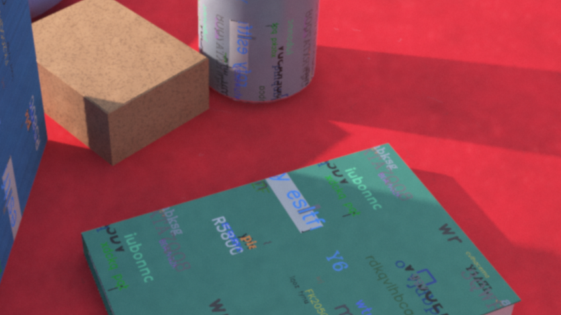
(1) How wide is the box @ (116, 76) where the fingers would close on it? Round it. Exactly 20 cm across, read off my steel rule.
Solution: 20 cm, going by the figure you gave.
